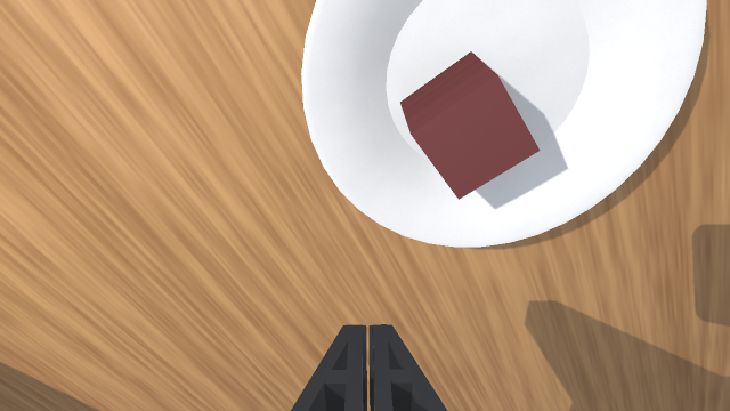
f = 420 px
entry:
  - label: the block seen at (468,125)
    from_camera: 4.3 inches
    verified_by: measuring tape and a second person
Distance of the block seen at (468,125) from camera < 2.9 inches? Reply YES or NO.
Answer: NO
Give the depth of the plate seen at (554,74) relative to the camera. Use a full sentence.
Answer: Relative to the camera, the plate seen at (554,74) sits at a depth of 5.1 inches.
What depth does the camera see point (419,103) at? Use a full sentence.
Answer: In camera coordinates, point (419,103) has a depth of 4.8 inches.
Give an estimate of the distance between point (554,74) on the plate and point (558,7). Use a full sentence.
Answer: A string stretched from point (554,74) on the plate to point (558,7) would measure 0.8 inches.
